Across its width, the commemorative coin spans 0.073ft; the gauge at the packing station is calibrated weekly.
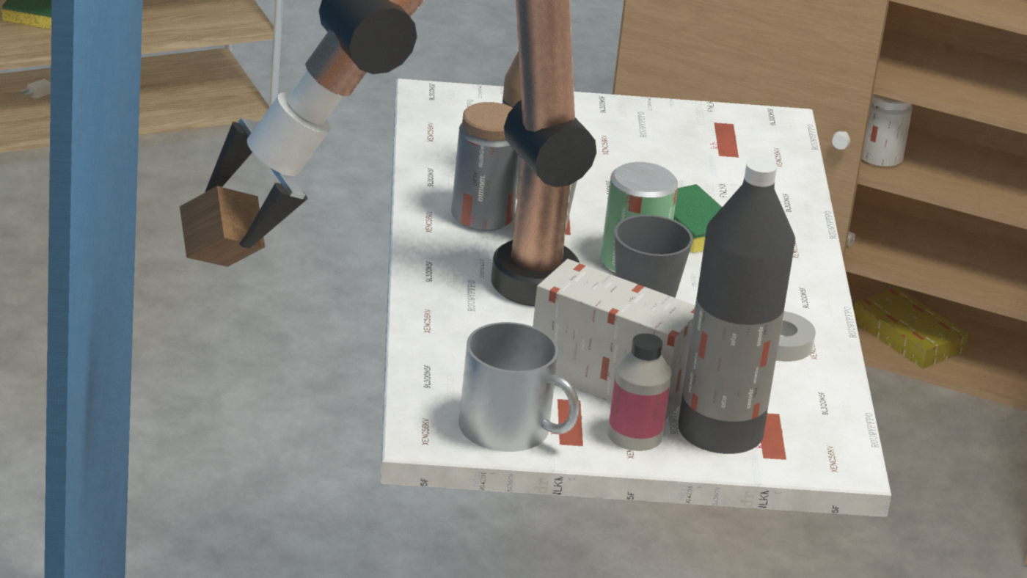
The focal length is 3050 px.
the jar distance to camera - 11ft
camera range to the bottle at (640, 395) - 9.9ft
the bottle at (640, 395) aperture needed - 0.2ft
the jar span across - 0.2ft
